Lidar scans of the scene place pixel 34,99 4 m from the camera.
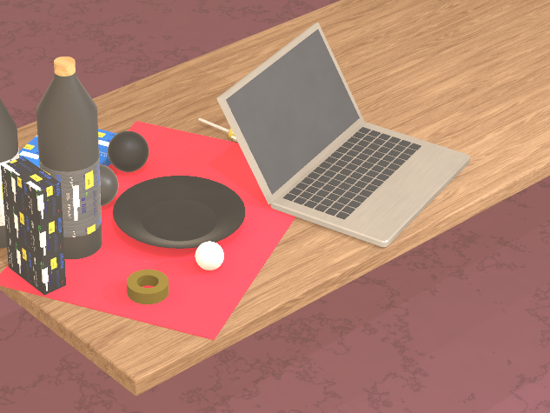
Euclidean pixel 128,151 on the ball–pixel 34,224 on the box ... 0.32 m.
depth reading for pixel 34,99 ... 4 m.
